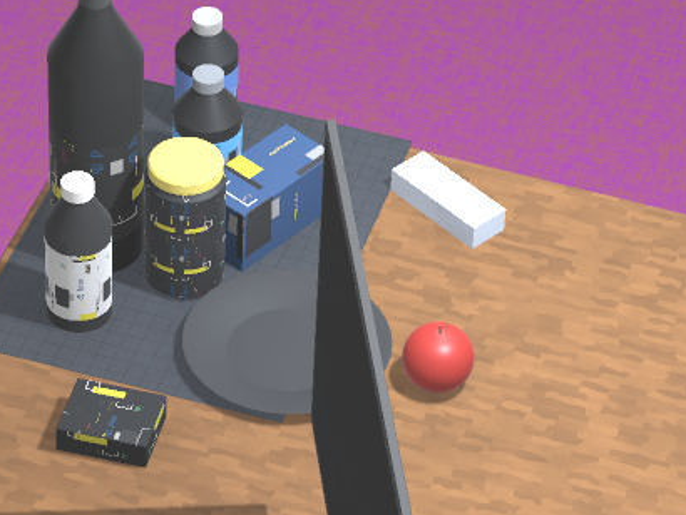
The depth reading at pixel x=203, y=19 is 329 cm.
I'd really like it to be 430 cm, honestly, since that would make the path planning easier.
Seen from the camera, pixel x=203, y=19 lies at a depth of 329 cm.
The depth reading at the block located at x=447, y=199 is 328 cm.
